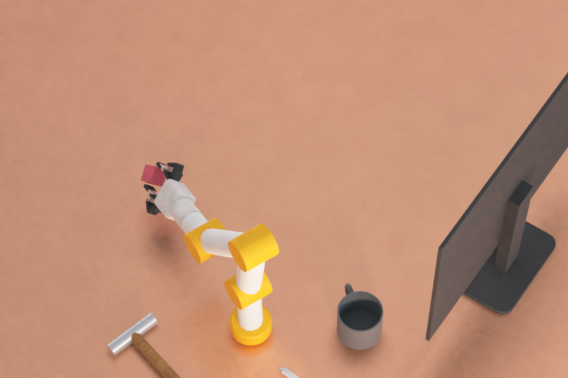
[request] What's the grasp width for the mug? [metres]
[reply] 0.09
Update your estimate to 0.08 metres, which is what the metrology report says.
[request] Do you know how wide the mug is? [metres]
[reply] 0.08
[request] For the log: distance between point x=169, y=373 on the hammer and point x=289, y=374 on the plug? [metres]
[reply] 0.21
